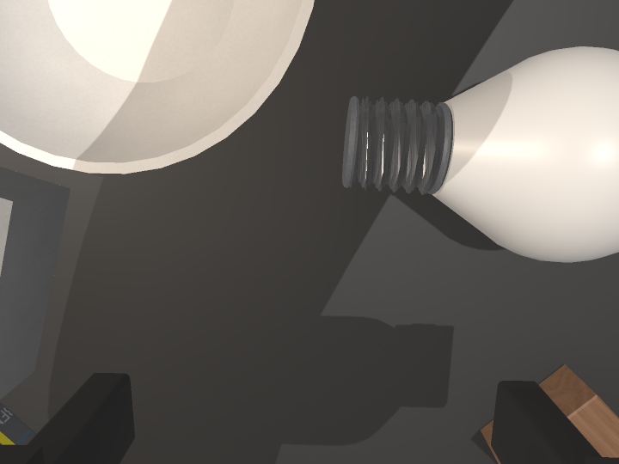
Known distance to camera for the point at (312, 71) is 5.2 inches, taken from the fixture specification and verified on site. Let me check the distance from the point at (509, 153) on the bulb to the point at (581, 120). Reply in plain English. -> I get 0.5 inches.
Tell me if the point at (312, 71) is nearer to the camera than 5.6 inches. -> Yes
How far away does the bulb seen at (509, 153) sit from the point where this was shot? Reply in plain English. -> The depth is 3.7 inches.
